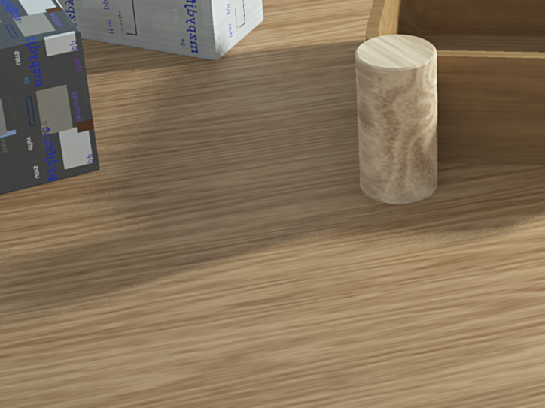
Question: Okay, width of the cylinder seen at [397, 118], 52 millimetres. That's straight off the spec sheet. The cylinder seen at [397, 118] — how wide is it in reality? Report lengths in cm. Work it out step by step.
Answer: Physical size: about 5.2 cm (given)
No estimate is needed, so the answer is 5.2 cm.
